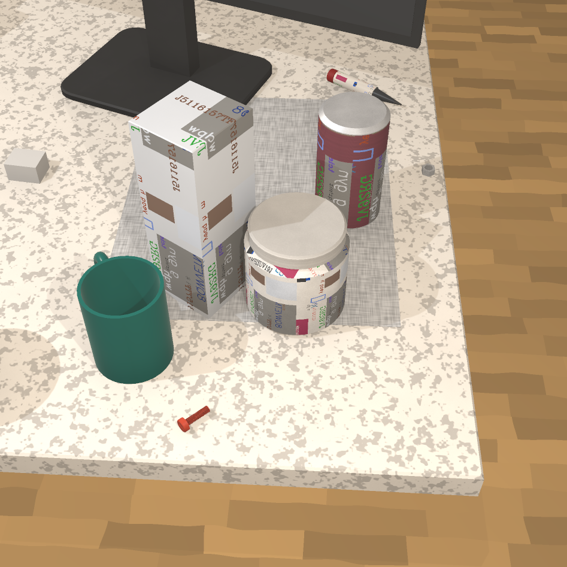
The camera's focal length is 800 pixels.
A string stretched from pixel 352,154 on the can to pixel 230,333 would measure 19.6 centimetres.
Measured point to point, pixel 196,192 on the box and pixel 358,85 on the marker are 41.2 centimetres apart.
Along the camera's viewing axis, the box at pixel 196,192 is 61.4 centimetres out.
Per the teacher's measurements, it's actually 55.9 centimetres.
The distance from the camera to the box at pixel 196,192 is 55.9 centimetres.
